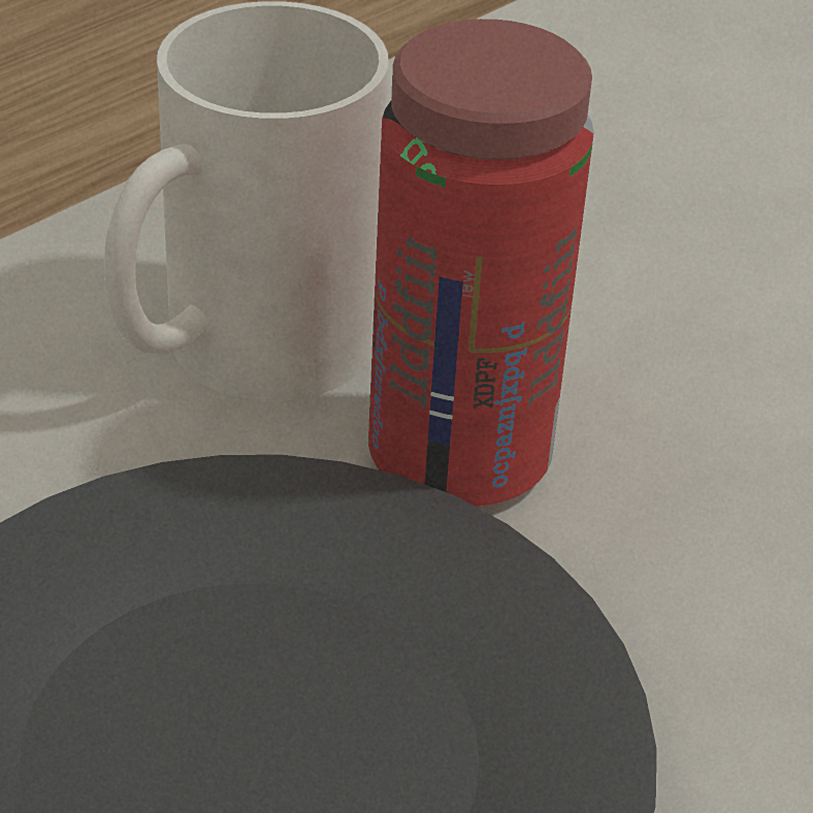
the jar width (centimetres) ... 6
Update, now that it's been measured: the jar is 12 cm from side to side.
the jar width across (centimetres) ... 12
